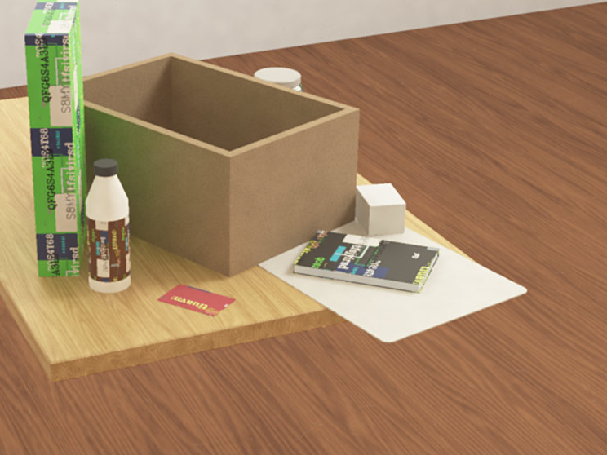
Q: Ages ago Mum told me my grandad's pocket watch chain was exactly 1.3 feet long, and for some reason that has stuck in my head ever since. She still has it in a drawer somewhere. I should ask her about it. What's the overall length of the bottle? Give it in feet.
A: About 0.6 feet, I think.
